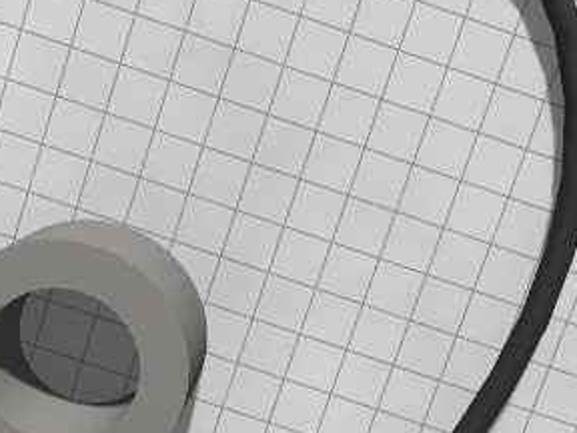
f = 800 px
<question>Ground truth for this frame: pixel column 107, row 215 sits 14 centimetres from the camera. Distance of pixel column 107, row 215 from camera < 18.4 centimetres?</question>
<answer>Yes</answer>
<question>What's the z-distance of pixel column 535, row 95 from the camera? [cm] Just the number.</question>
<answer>12.9</answer>
